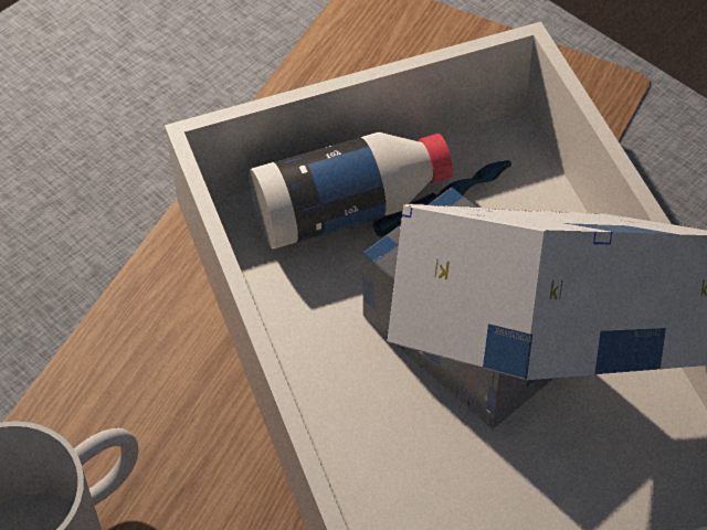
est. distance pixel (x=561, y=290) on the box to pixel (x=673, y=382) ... 24cm
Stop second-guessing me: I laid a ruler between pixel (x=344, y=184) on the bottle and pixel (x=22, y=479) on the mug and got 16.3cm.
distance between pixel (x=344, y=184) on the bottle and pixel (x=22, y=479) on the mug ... 16.3cm
